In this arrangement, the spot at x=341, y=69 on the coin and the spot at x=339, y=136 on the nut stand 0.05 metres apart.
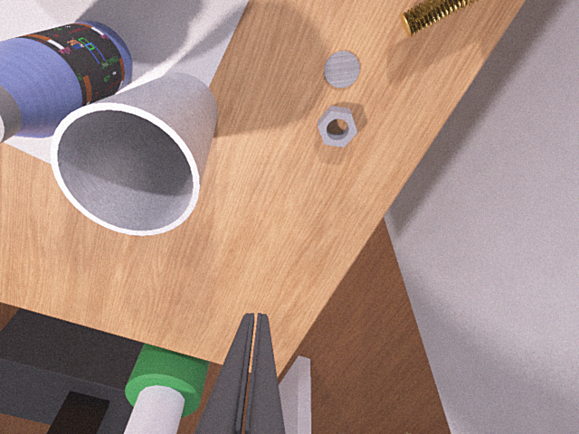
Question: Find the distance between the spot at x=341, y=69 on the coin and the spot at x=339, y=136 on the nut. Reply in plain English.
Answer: From the spot at x=341, y=69 on the coin to the spot at x=339, y=136 on the nut it is 0.05 metres.

